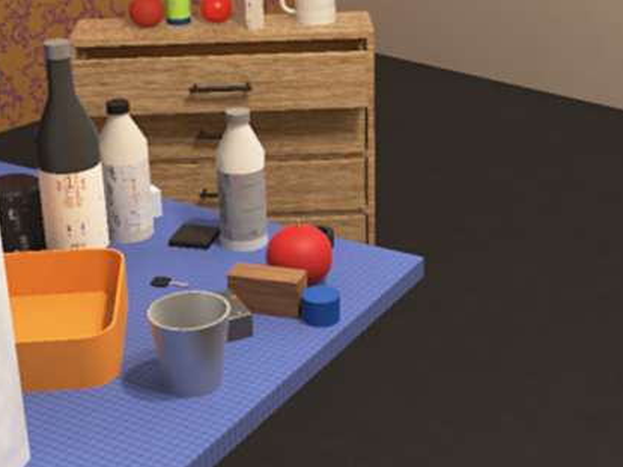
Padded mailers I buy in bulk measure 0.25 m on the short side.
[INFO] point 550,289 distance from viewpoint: 2.97 m.
